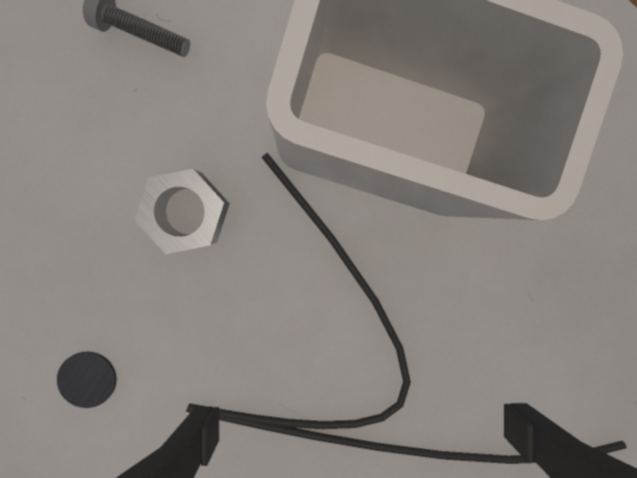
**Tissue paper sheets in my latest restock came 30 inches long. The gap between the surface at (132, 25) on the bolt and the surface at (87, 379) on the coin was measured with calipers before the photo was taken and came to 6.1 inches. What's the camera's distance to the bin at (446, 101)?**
The camera is 7.6 inches from the bin at (446, 101).

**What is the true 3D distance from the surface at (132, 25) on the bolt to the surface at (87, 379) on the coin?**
It's 6.1 inches, as stated.

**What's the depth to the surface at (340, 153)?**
The camera is 4.7 inches from the surface at (340, 153).

